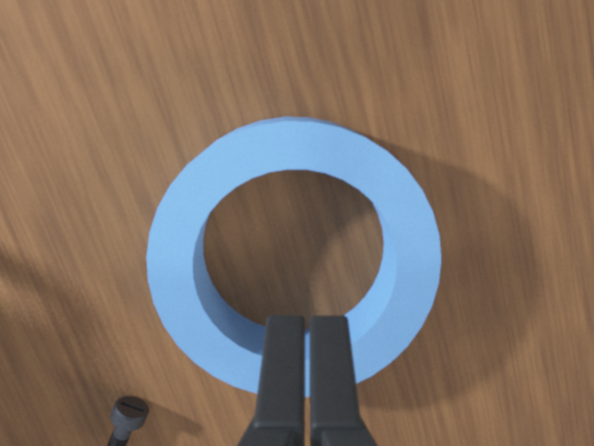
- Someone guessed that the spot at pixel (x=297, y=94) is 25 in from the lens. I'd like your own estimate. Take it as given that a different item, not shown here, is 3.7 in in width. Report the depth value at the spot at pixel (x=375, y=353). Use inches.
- Approx. 7.5 in.
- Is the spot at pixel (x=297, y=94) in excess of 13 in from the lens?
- No.
